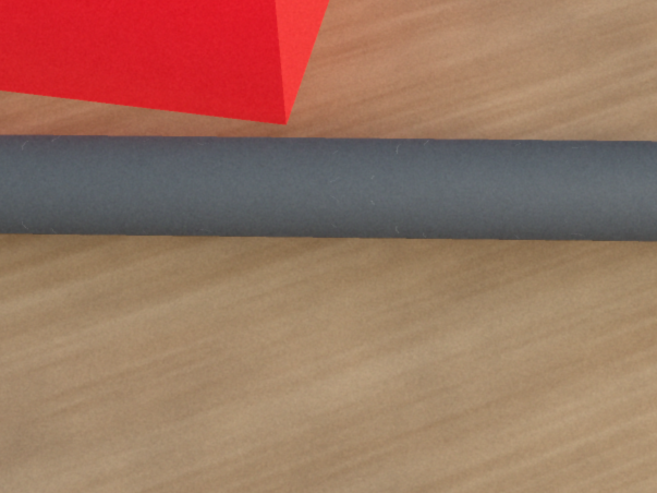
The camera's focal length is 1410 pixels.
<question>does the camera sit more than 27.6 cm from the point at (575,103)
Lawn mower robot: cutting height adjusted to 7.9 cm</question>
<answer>yes</answer>
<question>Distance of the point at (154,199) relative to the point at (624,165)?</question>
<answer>Somewhere around 11.3 cm.</answer>
